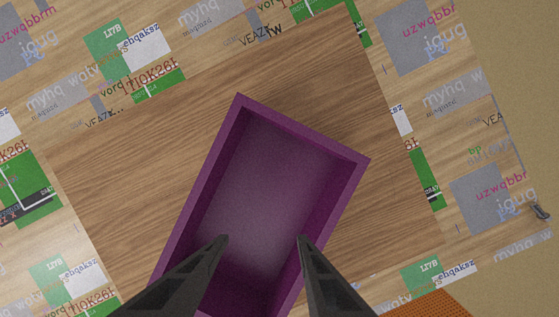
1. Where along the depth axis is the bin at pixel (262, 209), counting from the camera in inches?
8.1
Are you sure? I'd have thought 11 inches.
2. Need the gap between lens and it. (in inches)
8.1
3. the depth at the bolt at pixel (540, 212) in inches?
7.8
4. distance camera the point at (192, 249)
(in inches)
8.2
